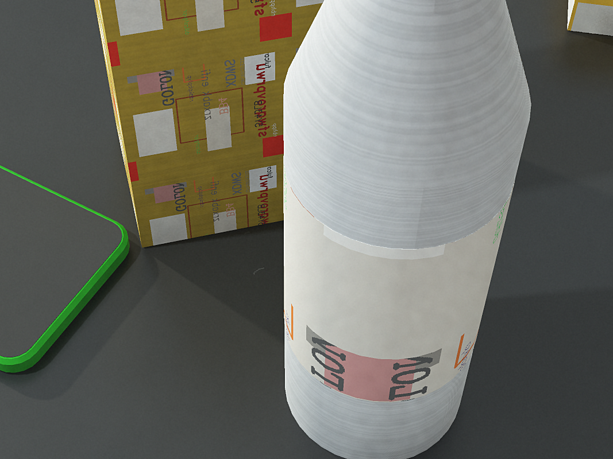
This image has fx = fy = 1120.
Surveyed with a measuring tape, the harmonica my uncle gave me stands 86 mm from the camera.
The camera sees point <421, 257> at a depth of 274 mm.
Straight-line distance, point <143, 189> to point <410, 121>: 165 mm.
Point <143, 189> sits 388 mm from the camera.
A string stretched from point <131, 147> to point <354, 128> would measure 140 mm.
